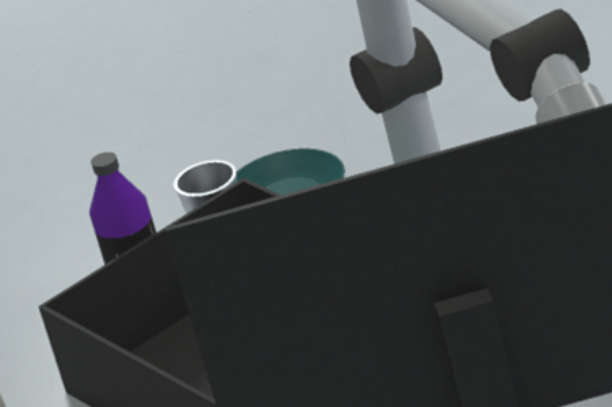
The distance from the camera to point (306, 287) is 370 cm.
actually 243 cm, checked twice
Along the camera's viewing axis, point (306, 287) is 243 cm out.
